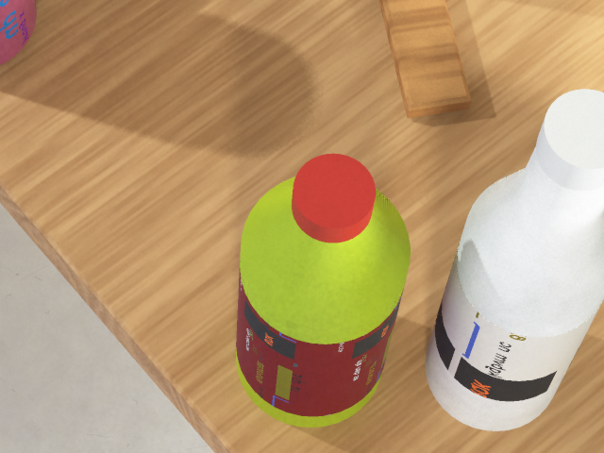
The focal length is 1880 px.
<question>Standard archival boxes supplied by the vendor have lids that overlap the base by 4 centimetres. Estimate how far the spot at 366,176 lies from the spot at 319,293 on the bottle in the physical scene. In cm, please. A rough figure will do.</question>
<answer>5</answer>
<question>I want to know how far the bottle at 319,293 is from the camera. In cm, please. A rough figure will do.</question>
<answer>70</answer>
